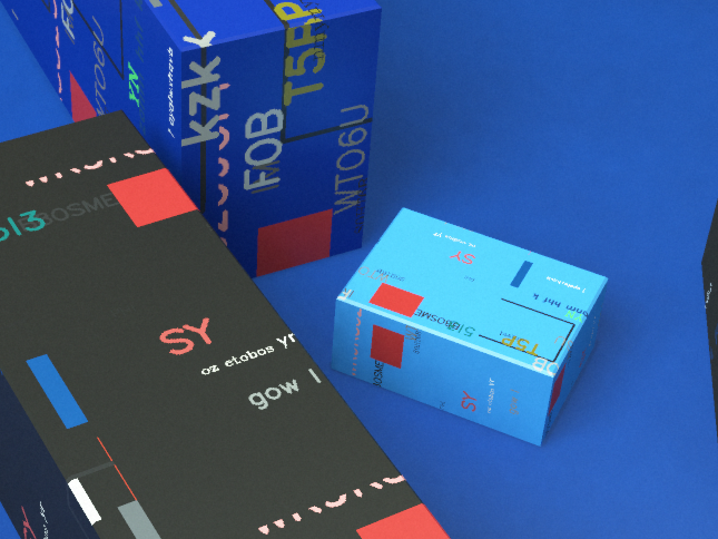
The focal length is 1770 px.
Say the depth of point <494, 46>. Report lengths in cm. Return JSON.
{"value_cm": 63.8}
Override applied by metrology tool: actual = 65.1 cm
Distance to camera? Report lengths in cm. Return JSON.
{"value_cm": 65.1}
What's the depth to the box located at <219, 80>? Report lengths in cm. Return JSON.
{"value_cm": 49}
